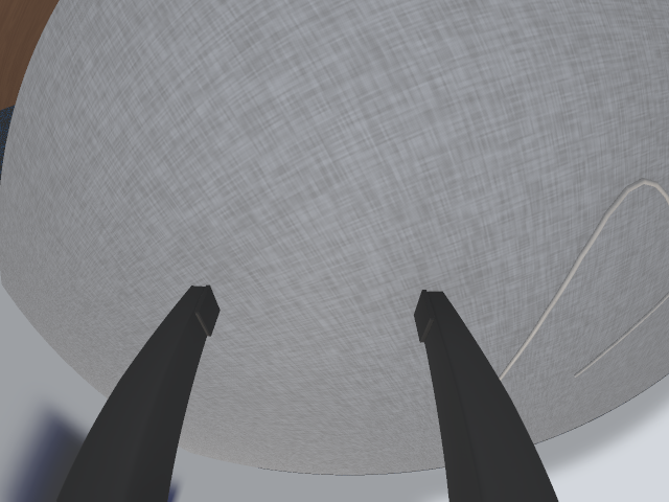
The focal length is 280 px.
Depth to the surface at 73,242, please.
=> about 13.4 centimeters
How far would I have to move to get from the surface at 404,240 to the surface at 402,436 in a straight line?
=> about 22.4 centimeters
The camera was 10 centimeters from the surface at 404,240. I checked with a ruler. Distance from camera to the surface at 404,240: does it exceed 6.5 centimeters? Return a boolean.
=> true
